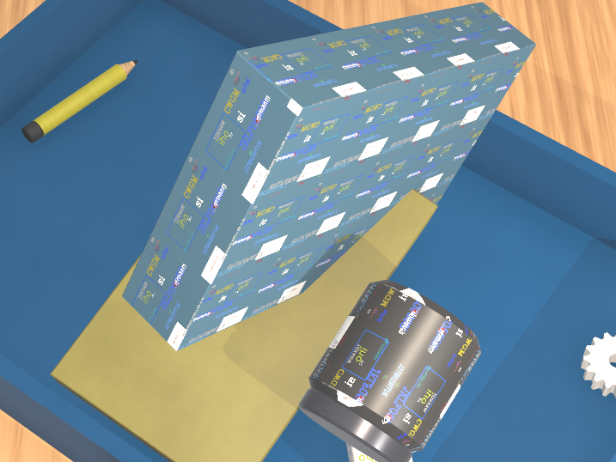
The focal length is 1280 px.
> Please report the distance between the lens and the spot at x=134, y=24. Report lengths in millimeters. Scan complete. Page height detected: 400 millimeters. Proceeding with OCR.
1161 millimeters
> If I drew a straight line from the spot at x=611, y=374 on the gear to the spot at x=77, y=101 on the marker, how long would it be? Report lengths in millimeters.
496 millimeters
